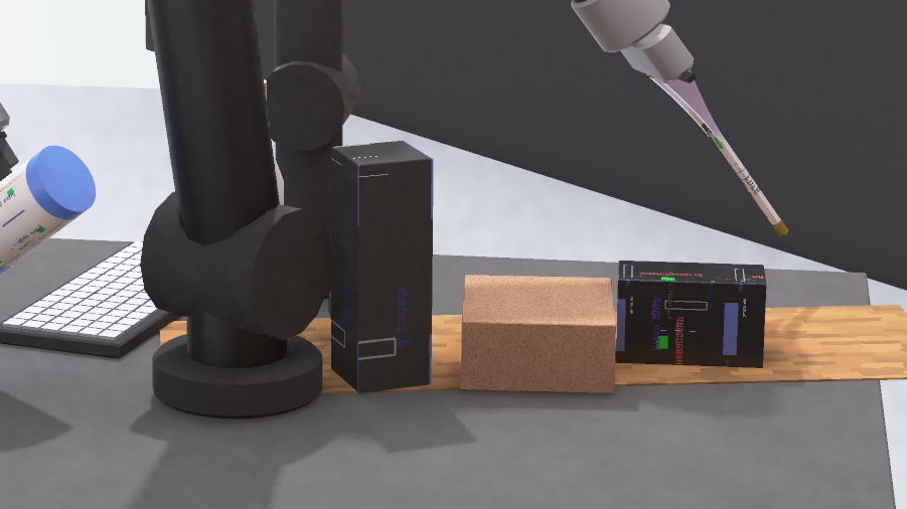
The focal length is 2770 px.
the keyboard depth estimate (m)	2.52
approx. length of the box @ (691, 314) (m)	0.13
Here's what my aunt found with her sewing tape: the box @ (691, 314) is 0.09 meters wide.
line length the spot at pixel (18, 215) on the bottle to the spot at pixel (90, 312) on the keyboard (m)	0.23
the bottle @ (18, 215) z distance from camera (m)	2.35
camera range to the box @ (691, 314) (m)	2.43
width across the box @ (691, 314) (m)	0.09
